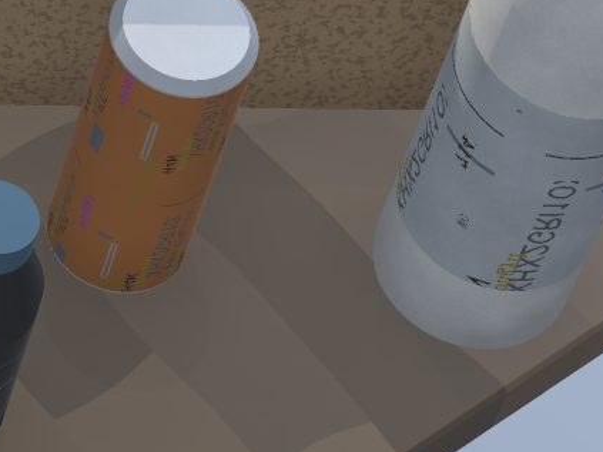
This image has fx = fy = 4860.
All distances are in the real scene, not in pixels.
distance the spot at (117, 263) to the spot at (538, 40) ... 20 cm
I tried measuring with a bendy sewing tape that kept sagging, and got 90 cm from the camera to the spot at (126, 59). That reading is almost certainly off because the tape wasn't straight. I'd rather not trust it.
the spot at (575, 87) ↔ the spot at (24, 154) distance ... 24 cm
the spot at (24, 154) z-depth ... 180 cm
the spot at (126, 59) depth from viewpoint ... 167 cm
